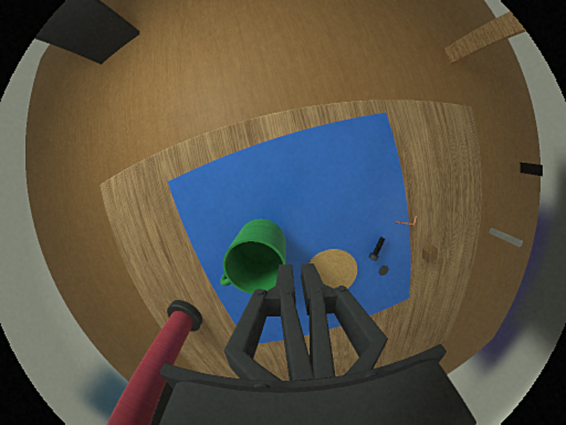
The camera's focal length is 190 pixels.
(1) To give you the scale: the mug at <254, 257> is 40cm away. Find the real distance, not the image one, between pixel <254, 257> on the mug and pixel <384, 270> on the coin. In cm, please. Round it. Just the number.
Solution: 32
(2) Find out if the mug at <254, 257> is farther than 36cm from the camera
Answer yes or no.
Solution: yes
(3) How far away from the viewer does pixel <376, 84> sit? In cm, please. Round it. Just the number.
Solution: 108
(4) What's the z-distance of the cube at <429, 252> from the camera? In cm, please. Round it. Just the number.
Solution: 37
